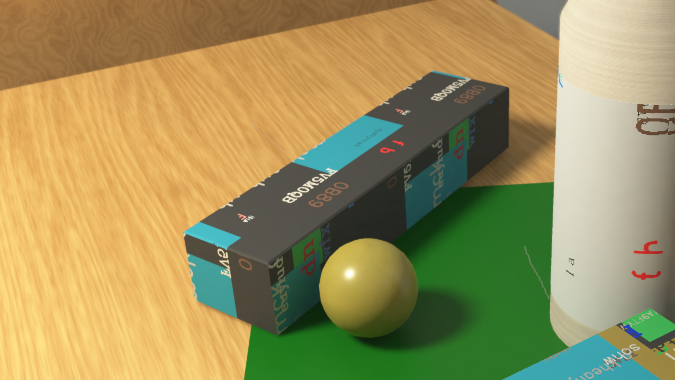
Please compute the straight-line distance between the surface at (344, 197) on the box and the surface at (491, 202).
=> 9.2 cm
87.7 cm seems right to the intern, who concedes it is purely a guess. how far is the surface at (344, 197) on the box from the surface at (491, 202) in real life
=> 9.2 cm
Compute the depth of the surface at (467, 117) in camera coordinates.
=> 50.5 cm
